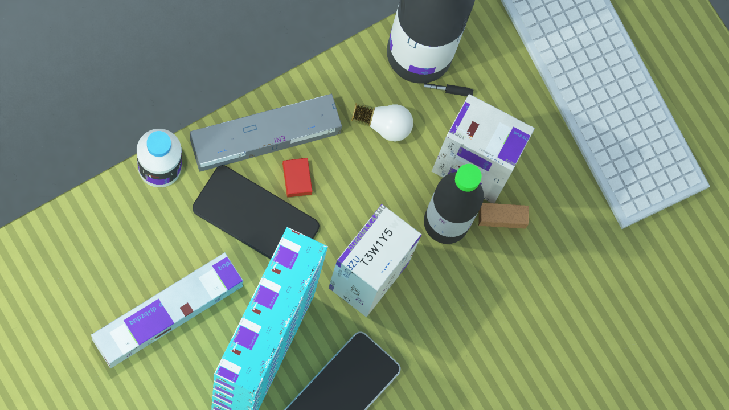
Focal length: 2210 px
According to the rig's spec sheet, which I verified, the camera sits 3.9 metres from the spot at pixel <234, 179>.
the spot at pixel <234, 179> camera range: 3.9 metres
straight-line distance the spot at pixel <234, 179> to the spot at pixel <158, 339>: 0.32 metres
